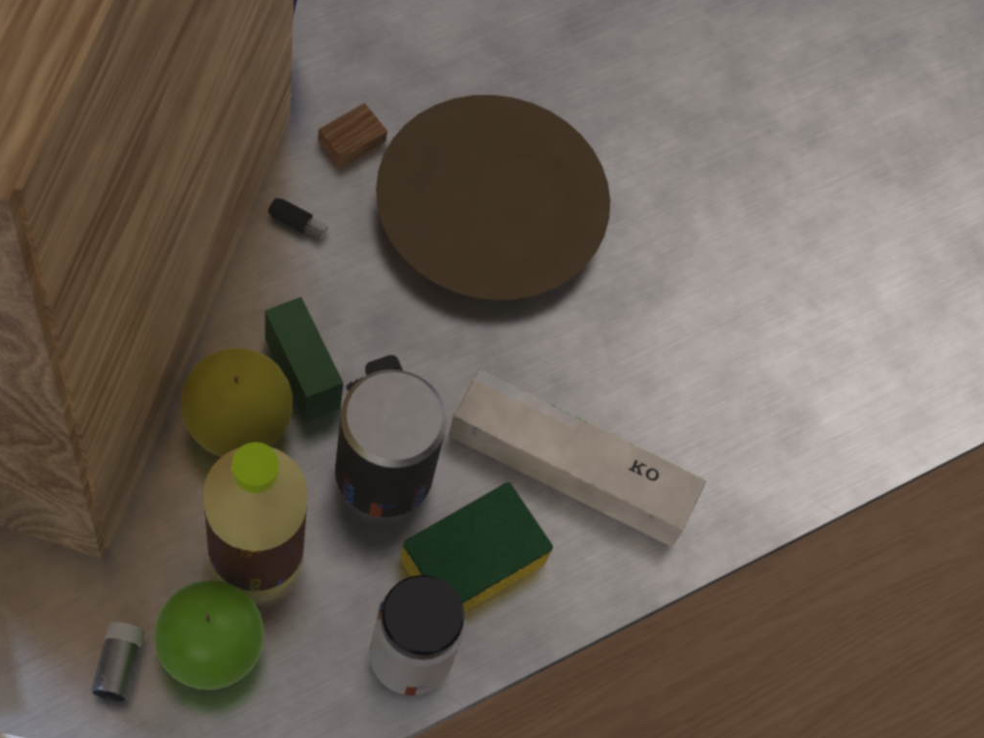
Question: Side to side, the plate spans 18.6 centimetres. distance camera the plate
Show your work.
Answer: Physical size ~ 18.6 cm (from the question)
Opposite edges: (377, 197), (609, 197)
Apparent size = 609 - 377 = 232 px
Focal length ~ 1740 px
Depth = focal length * physical size / apparent size = 1740 * 18.6 / 232 = 139.5 cm
